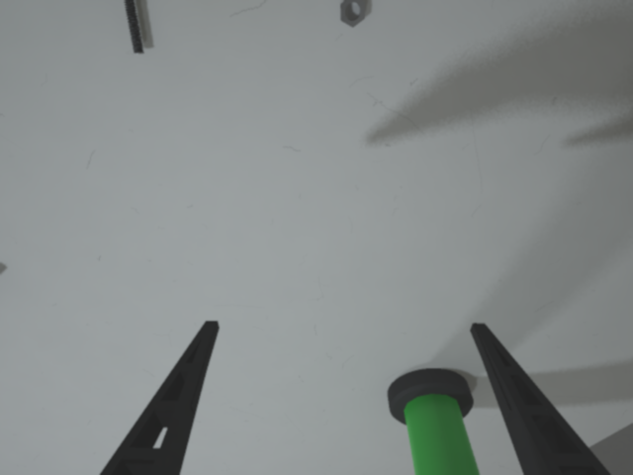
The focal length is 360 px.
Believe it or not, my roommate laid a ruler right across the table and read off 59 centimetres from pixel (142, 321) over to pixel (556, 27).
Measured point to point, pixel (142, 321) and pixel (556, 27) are 59 centimetres apart.
